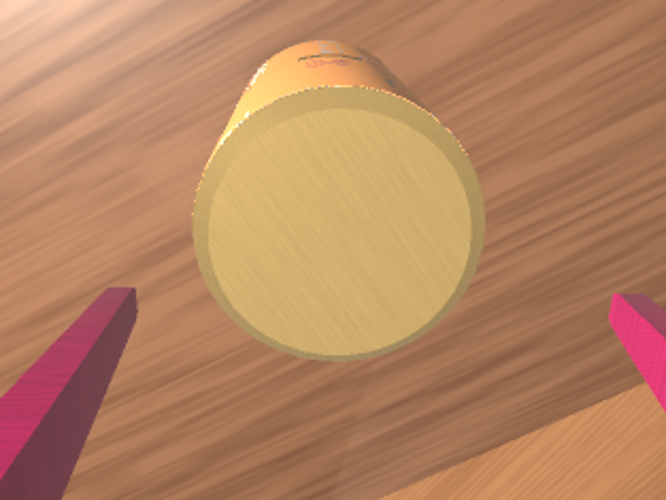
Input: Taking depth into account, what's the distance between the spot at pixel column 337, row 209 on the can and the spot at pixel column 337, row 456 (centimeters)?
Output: 20.2 cm.
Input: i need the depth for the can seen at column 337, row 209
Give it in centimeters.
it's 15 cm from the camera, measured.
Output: 15 cm.
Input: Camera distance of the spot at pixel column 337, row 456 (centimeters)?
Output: 32.5 cm.
